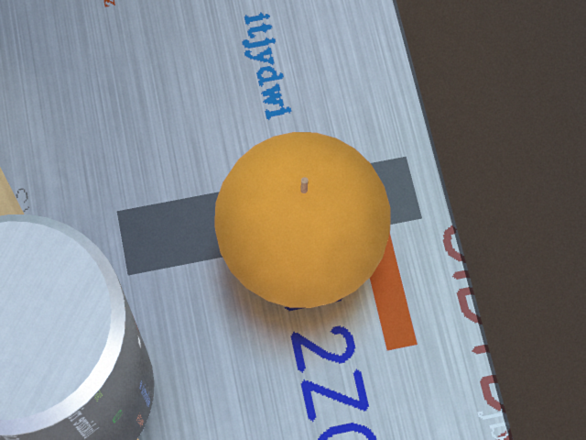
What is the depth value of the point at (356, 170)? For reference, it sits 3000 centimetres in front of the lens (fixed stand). That 3000 centimetres doesn't fit this picture. I'd estimate 48.1 centimetres.
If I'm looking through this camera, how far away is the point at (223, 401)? 50.9 centimetres
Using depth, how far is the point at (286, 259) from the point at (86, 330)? 9.4 centimetres
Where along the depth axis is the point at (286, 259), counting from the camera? 47.1 centimetres
